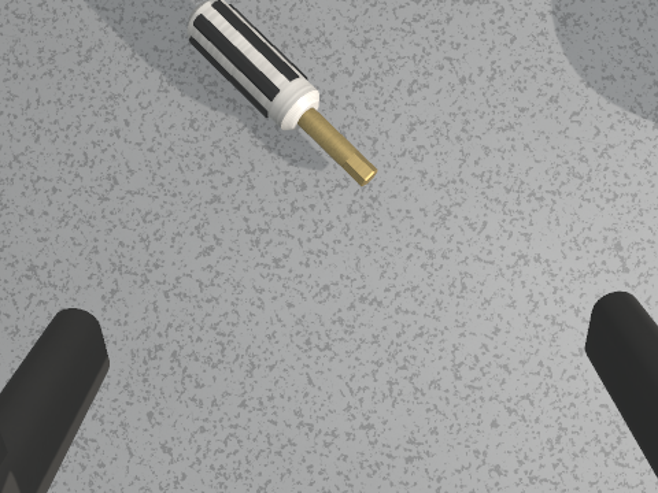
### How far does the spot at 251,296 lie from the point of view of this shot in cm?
Measured from the camera, the spot at 251,296 is 23.3 centimetres away.

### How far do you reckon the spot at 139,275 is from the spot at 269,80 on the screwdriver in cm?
A straight line from the spot at 269,80 on the screwdriver to the spot at 139,275 would be 8.8 centimetres long.

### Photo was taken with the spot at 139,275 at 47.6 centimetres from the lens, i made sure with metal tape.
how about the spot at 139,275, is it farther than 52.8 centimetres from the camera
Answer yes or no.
No.

